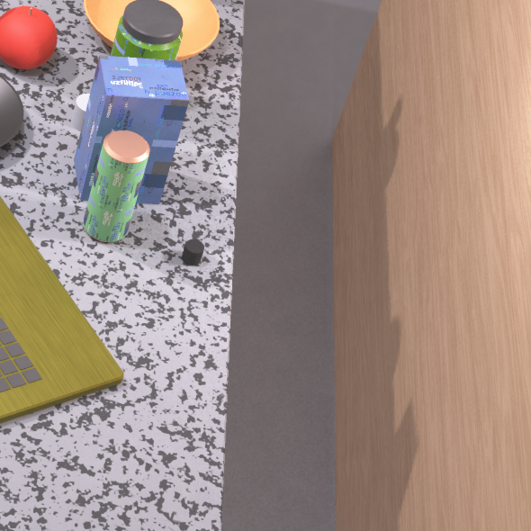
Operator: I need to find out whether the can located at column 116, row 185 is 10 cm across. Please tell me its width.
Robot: Around 5 cm.
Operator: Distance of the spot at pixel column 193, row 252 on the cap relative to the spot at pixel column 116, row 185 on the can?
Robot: Around 13 cm.
